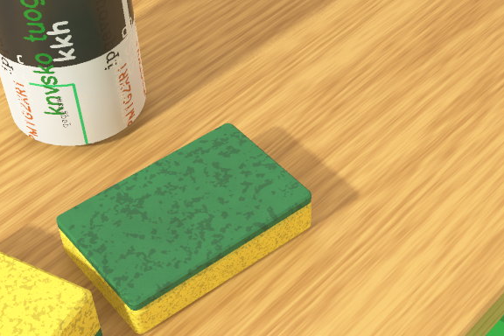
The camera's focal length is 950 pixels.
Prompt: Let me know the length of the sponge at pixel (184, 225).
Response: About 104 mm

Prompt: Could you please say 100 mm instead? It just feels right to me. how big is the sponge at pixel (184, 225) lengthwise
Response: About 104 mm

